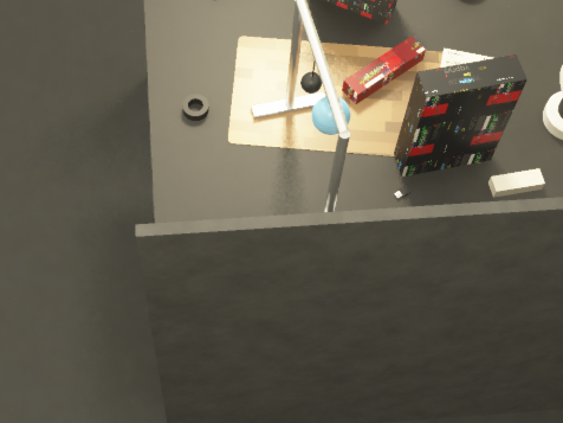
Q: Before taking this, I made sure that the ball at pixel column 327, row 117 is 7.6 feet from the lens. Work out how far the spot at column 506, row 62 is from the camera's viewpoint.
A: Depth: 8.1 feet.
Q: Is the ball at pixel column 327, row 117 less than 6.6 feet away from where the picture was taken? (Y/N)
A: N
